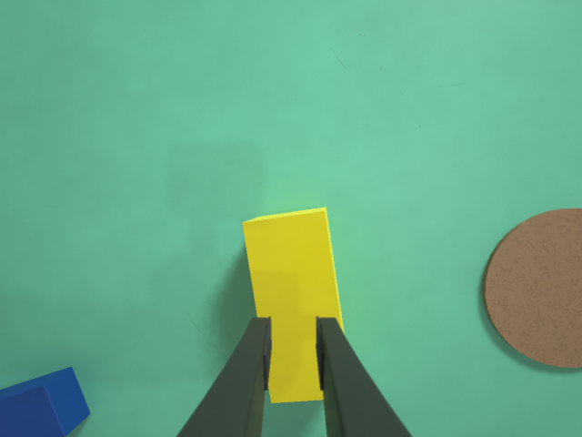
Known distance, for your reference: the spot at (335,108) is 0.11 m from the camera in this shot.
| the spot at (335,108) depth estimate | 0.11 m |
